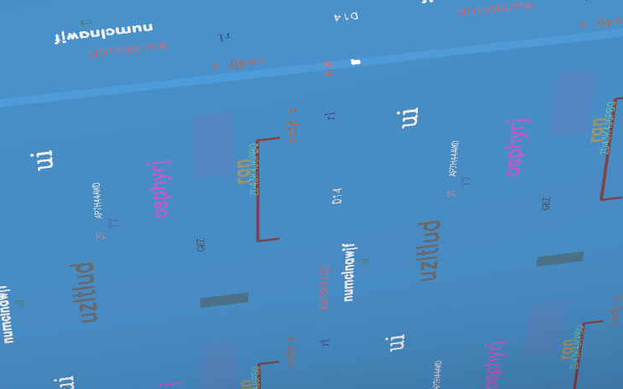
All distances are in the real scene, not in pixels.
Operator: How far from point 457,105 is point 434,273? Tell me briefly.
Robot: From point 434,273 to point 457,105 it is 39 millimeters.
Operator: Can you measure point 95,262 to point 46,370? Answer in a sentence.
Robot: The direct distance between point 95,262 and point 46,370 works out to 27 millimeters.
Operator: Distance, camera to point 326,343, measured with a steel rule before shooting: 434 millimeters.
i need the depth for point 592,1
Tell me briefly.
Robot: The range from the camera to point 592,1 is 394 millimeters.
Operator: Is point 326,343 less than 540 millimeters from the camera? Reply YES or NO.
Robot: YES
